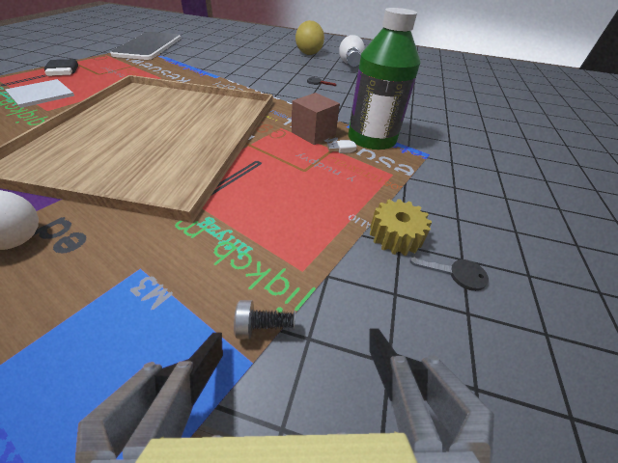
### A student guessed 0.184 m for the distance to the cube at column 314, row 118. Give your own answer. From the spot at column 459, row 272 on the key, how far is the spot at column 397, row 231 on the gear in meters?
0.057 m or so.

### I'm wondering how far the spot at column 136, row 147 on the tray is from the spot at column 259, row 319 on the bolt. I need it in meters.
It's about 0.258 m.

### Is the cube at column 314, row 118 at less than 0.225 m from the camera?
no

